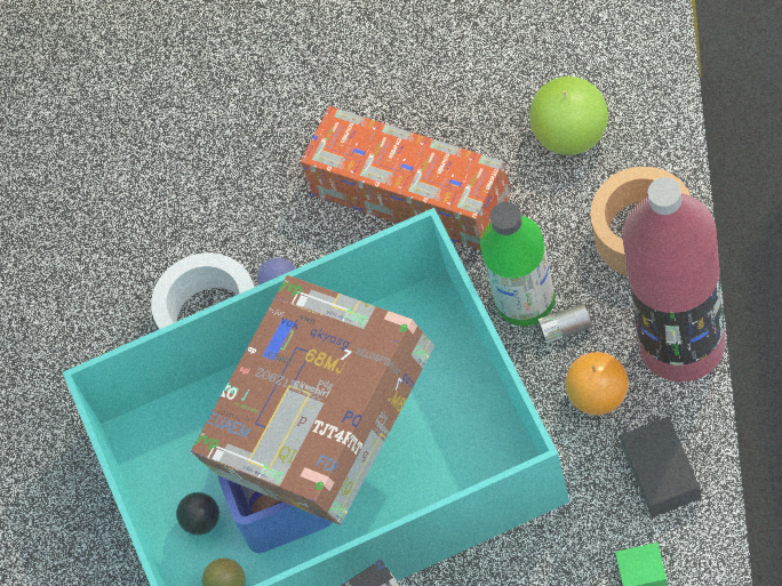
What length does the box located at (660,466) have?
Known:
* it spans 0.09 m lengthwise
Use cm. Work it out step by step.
Actual span ~ 9.0 cm (as stated)
No estimate is needed, so the answer is 9.0 cm.
